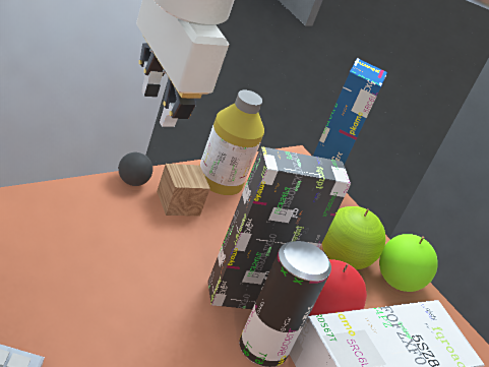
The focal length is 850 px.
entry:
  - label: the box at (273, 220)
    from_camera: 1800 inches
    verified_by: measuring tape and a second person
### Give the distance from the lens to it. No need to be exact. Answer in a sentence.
Roughly 33 inches. The 1800 inches figure must have the wrong number or unit.

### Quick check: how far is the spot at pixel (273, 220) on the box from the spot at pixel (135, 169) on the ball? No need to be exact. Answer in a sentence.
I get 9 inches.

